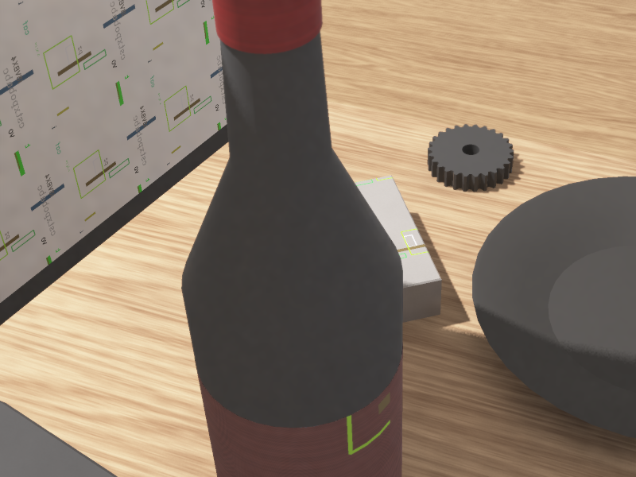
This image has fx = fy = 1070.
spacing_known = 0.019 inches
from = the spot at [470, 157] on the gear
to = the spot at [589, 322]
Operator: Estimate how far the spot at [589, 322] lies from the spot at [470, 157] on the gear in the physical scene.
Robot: Roughly 5.8 inches. The 0.019 inches figure must have the wrong number or unit.
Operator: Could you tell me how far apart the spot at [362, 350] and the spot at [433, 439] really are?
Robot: 8.2 inches
